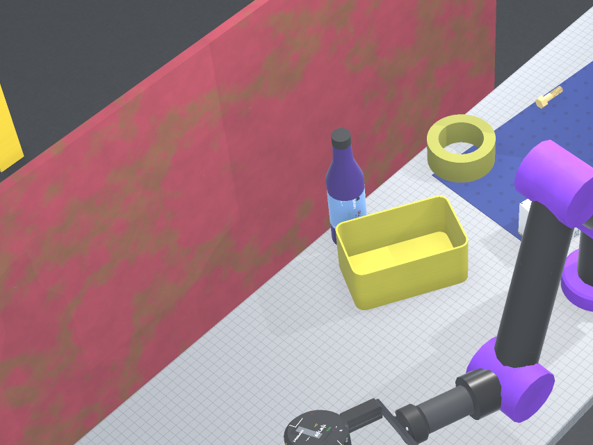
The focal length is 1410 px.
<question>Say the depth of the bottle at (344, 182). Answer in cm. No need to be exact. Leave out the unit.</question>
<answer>218</answer>
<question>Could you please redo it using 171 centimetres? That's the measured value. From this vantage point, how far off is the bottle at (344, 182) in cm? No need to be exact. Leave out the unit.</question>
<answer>171</answer>
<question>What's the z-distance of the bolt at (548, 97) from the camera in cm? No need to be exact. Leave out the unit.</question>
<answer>193</answer>
